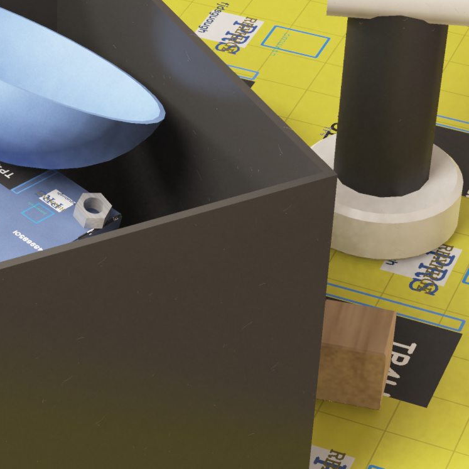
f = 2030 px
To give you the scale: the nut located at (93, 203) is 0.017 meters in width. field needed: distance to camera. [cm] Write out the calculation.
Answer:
Physical span = 1.7 cm (as stated)
Opposite edges: (78, 202), (107, 219)
Apparent span = √((107 - 78)² + (219 - 202)²) = 34 px
Depth = focal length · physical span / apparent span = 2030 · 1.7 / 34 = 101.5 cm
